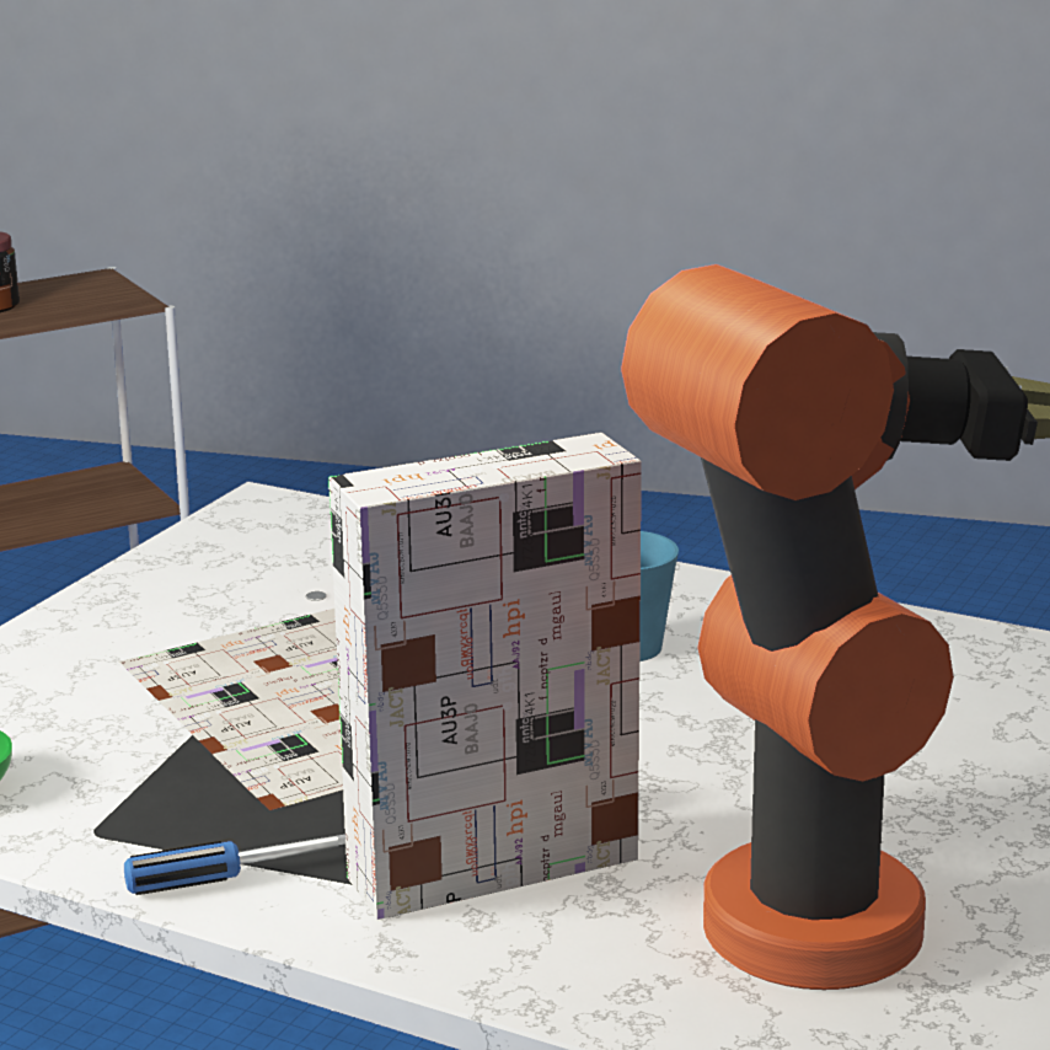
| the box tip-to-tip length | 0.3 metres |
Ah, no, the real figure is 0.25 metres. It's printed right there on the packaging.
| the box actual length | 0.25 metres |
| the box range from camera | 1.24 metres |
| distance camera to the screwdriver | 1.3 metres |
